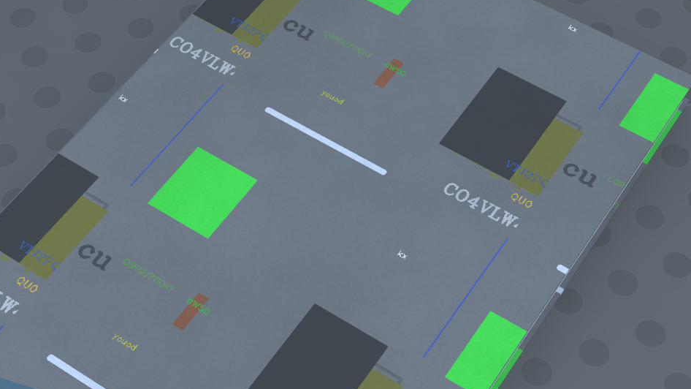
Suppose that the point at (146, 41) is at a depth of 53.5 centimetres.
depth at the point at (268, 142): 49.1 centimetres
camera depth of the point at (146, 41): 53.5 centimetres
